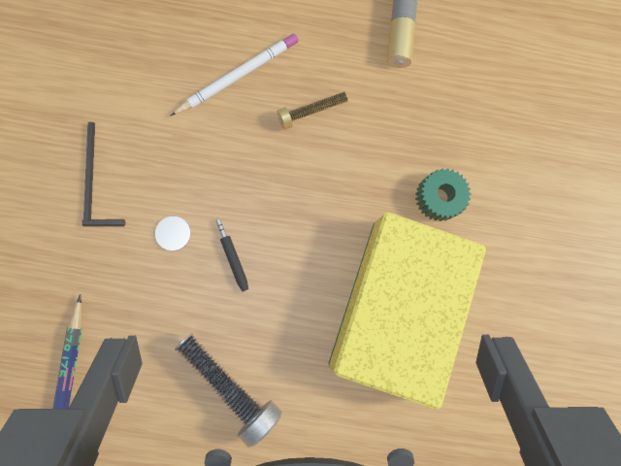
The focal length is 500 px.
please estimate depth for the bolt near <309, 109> 36.1 cm.
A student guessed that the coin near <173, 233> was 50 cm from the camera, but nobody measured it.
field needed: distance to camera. 35 cm.
